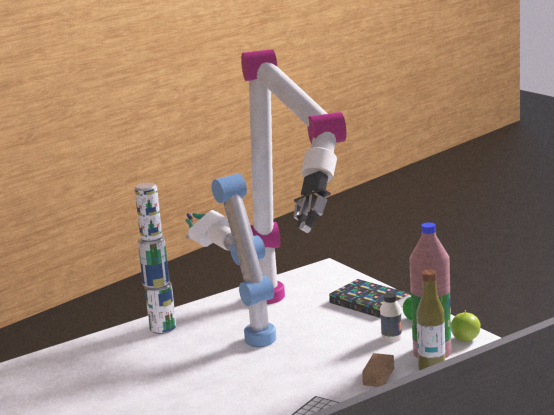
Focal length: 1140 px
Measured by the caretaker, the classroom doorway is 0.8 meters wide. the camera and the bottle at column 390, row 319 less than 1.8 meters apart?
No.

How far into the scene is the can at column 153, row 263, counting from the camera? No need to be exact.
2.7 meters.

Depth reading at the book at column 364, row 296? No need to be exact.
2.9 meters.

